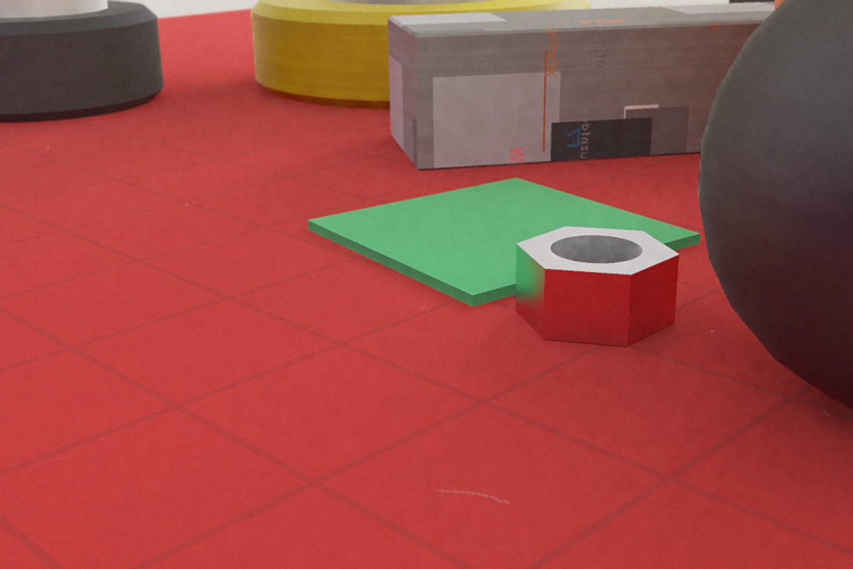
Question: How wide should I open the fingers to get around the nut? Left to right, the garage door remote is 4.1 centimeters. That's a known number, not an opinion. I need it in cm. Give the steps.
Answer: Distance: about 19.8 cm
Endpoints: (516, 281), (676, 291)
Apparent size = sqrt((676 - 516)^2 + (291 - 281)^2) = 160 px
Focal length: about 1090 px
Actual size = distance * apparent size / focal length = 19.8 * 160 / 1090 = 2.9 cm
